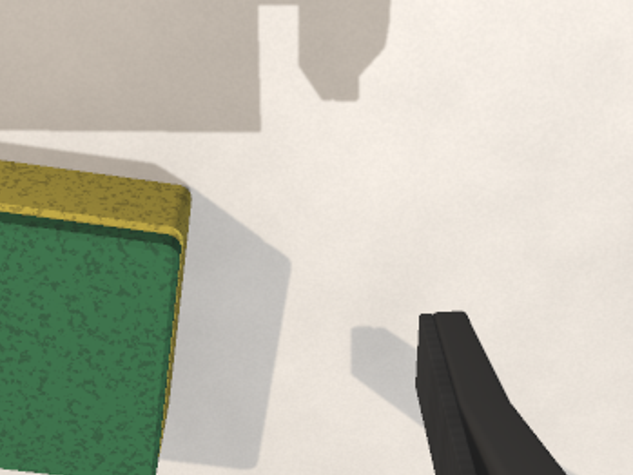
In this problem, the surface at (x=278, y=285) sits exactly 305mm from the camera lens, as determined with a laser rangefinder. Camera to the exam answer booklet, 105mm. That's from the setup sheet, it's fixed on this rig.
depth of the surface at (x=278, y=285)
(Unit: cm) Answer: 30.5cm
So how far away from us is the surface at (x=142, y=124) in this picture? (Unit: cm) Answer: 28cm
